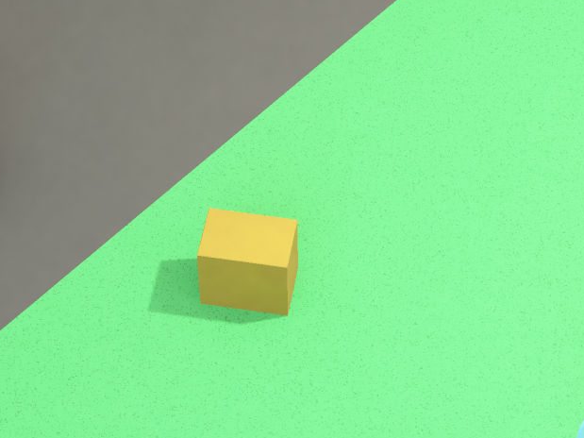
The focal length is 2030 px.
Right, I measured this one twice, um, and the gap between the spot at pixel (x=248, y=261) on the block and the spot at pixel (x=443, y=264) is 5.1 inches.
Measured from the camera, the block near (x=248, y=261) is 45.8 inches away.
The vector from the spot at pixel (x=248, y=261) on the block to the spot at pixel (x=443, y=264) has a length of 5.1 inches.
